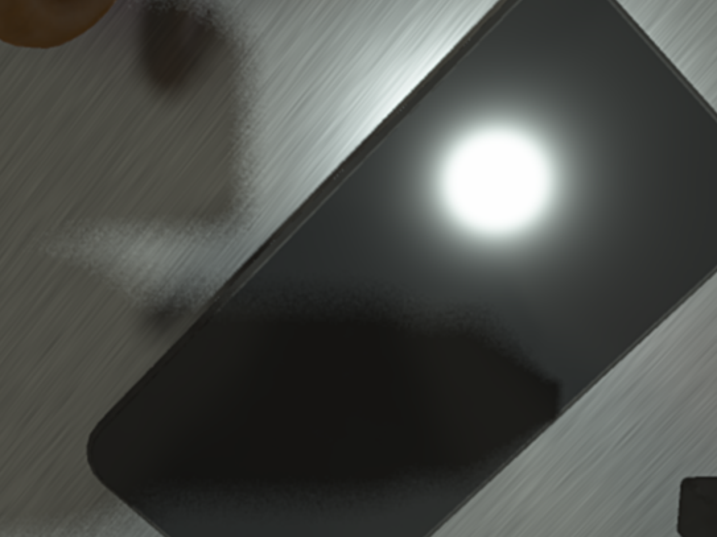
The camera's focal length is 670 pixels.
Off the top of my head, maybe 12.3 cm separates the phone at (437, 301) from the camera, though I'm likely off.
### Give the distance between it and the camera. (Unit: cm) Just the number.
14.5

